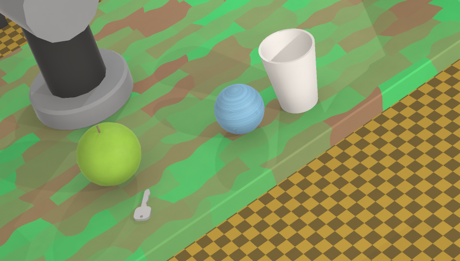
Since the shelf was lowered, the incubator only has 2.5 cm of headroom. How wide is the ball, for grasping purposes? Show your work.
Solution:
Distance from the camera ≈ 118.5 cm
Edges: (214, 109), (264, 109)
Apparent size = 264 - 214 = 50 px
Focal length ≈ 950 px
True size = distance from the camera * apparent size / focal length = 118.5 * 50 / 950 = 6.2 cm
